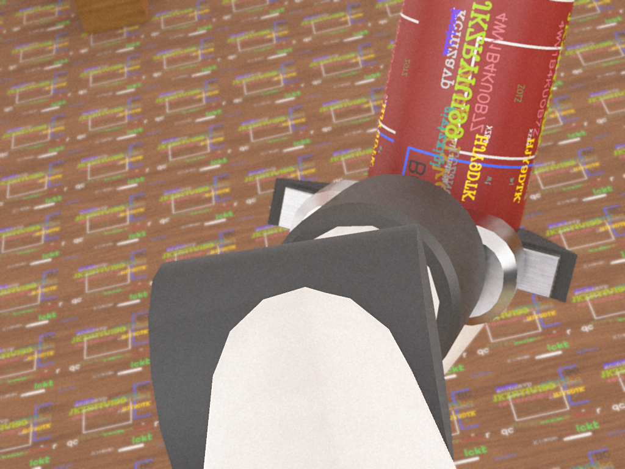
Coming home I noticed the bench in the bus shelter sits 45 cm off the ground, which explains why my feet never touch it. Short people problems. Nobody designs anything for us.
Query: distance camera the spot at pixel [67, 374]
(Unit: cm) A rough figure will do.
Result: 236 cm
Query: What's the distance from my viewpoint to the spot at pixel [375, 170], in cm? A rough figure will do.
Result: 61 cm
